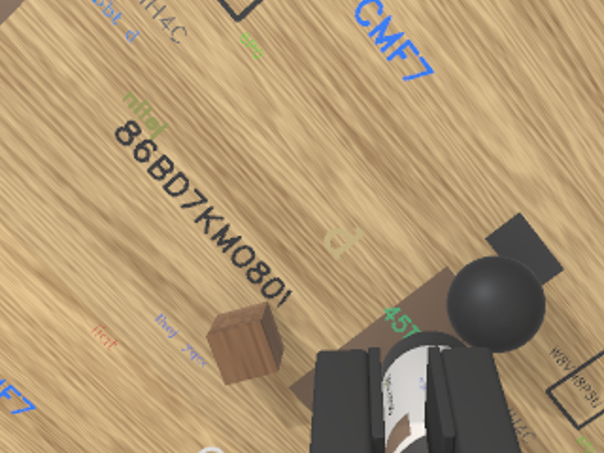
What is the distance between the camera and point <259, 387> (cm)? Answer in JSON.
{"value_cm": 30.3}
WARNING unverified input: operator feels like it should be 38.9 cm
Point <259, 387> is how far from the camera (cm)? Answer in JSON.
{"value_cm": 30.3}
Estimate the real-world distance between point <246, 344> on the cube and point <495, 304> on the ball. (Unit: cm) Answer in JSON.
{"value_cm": 10.2}
